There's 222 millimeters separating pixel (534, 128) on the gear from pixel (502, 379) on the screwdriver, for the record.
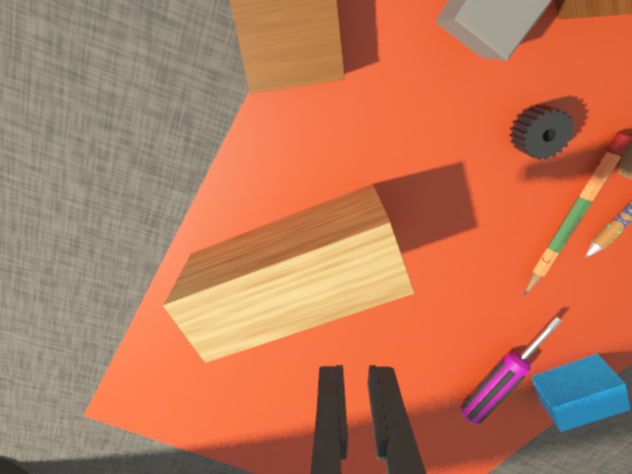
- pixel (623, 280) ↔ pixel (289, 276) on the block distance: 286 millimeters
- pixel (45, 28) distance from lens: 226 millimeters
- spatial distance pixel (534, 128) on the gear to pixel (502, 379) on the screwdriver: 222 millimeters
